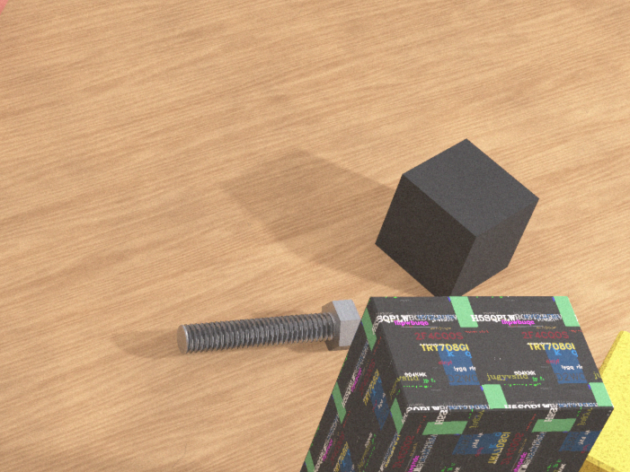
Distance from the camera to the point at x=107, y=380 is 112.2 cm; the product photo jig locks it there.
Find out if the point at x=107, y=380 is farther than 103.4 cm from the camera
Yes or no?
Yes.
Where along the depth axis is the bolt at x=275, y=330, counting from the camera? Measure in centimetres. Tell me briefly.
115.7 cm.
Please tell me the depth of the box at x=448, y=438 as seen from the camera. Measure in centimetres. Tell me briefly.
94.4 cm.
